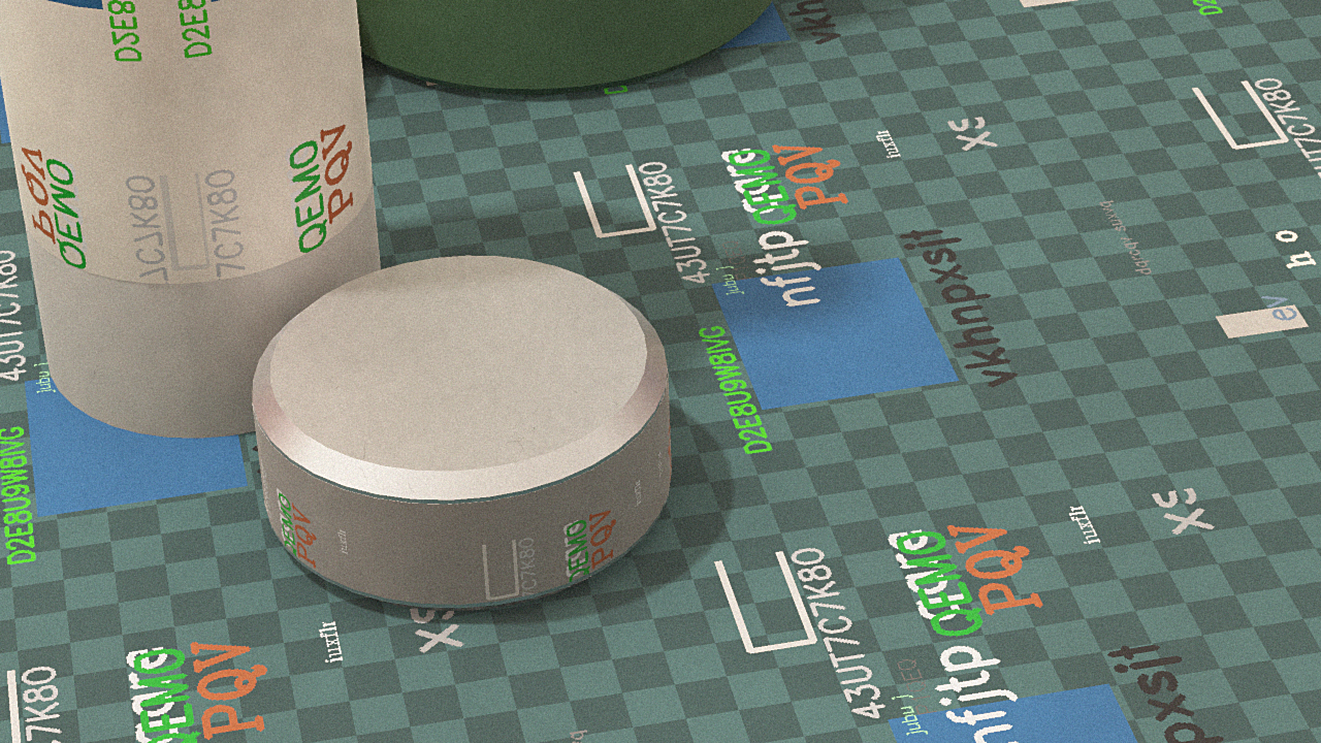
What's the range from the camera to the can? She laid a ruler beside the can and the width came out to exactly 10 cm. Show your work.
Physical size ≈ 10.0 cm (as stated)
Edge pixels: (257, 441), (669, 425)
Apparent size = √((669 − 257)² + (441 − 425)²) = 412 px
Focal length ≈ 3400 px
Distance = focal length × physical size ÷ apparent size = 3400 × 10.0 ÷ 412 = 82.5 cm
